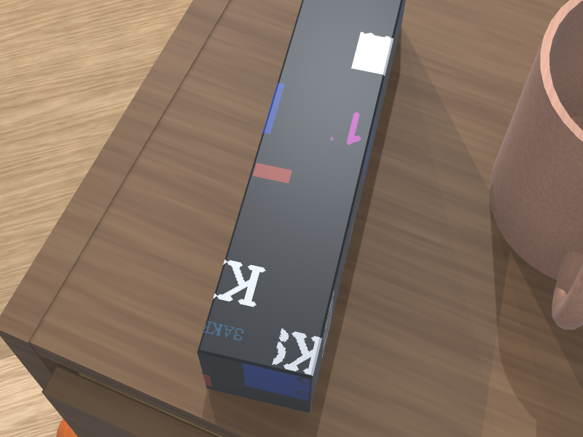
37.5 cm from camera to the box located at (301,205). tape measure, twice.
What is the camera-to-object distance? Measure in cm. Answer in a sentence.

The camera sees the box located at (301,205) at a depth of 37.5 cm.

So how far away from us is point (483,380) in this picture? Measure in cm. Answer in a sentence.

The camera sees point (483,380) at a depth of 39.3 cm.

